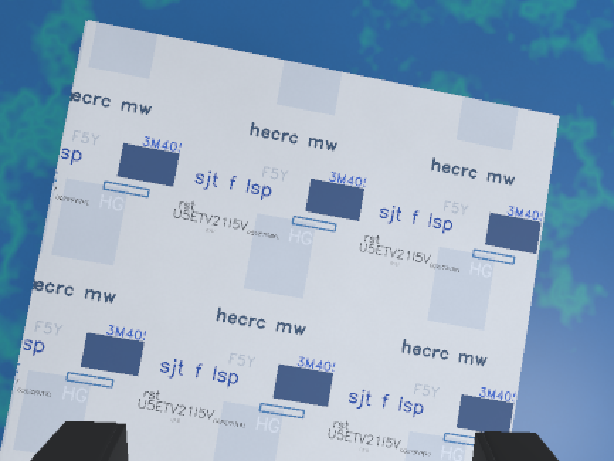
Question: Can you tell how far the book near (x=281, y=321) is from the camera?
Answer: 21 cm

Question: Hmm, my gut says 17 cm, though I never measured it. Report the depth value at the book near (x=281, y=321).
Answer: 21 cm

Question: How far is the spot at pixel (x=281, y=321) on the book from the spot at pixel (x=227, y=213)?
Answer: 3.7 cm

